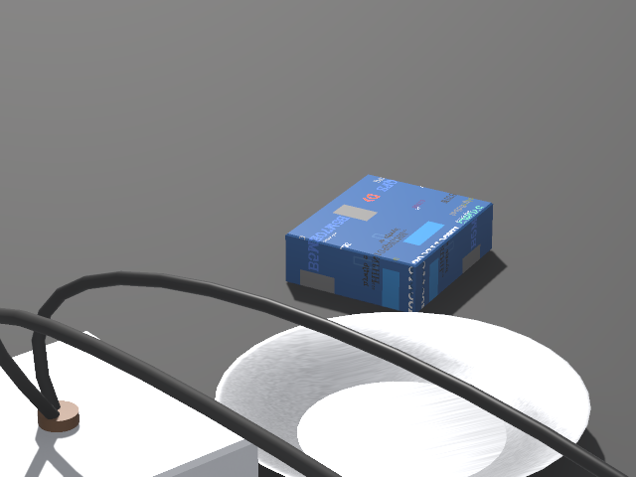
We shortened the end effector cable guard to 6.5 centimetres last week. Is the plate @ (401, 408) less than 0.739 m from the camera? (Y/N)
N
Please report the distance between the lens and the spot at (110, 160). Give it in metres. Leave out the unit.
1.258
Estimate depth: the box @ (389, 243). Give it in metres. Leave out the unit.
1.102
